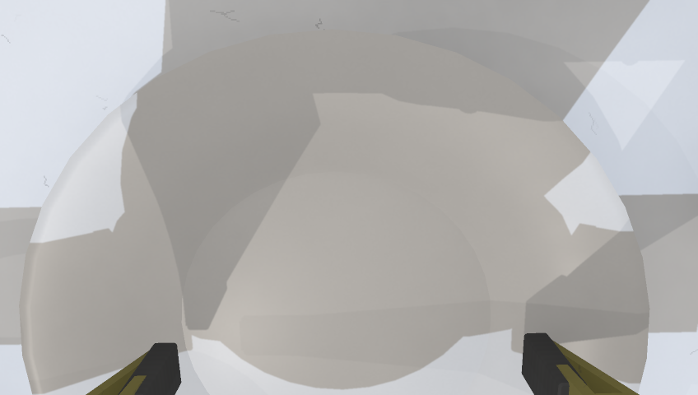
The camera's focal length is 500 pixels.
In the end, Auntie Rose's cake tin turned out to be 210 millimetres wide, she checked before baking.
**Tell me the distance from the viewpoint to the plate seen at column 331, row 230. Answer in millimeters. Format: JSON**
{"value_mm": 139}

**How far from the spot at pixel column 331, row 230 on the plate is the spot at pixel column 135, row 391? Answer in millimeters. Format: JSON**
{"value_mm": 61}

